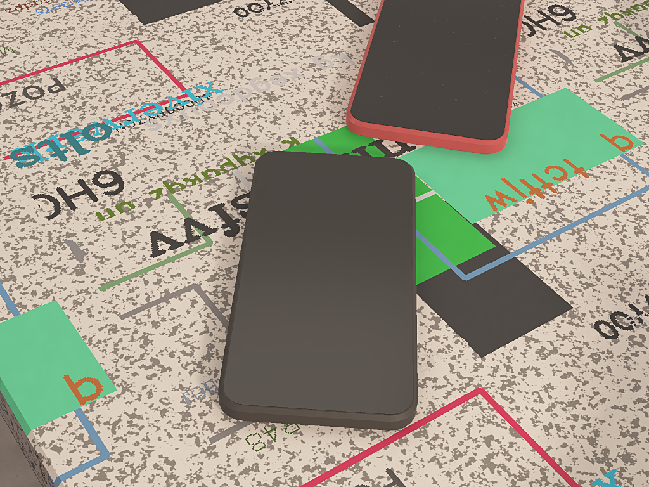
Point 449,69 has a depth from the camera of 21 in.
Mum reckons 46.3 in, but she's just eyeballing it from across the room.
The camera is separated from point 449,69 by 21 in.
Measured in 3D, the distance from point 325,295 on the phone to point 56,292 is 4.2 in.
